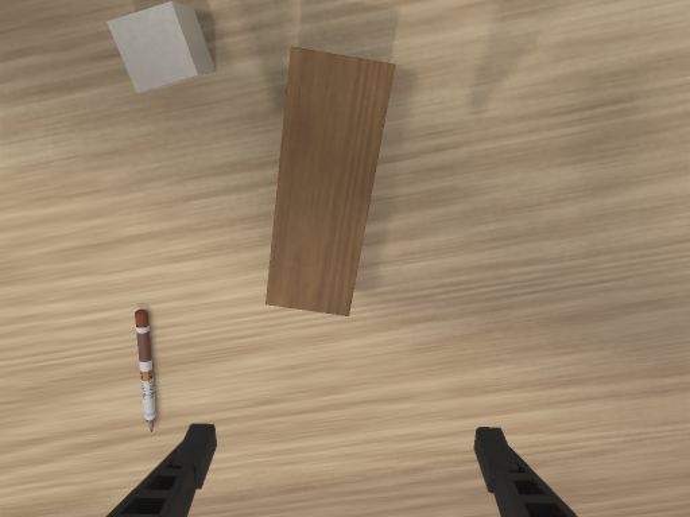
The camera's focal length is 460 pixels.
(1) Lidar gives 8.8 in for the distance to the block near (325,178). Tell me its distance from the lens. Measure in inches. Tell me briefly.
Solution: That's 8.8 in.
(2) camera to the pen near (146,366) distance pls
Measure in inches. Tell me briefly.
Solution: It's 11.9 in away.
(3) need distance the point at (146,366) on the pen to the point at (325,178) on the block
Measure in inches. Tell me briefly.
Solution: It comes to 7.1 in.
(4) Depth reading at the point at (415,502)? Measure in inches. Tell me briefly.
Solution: The camera is 14.1 in from the point at (415,502).
